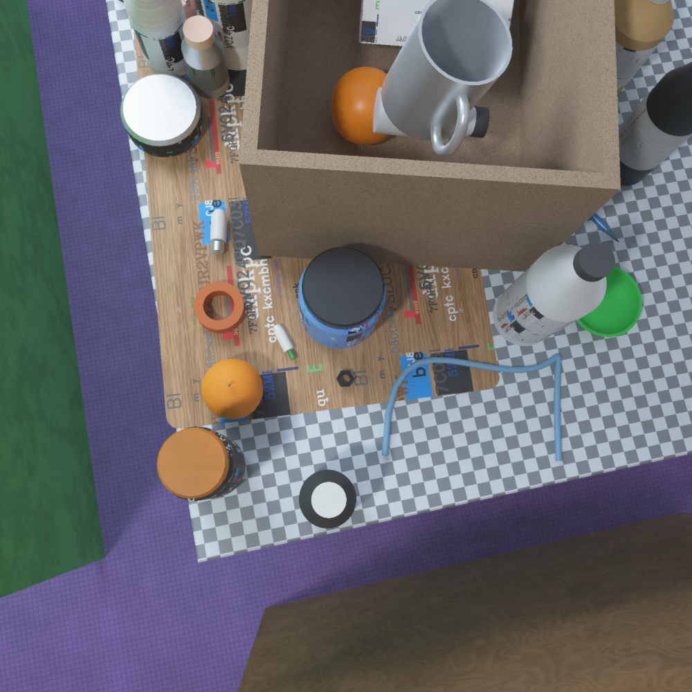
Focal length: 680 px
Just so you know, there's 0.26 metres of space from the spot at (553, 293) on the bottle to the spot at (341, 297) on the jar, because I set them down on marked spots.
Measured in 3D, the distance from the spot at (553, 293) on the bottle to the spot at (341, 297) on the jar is 0.26 metres.
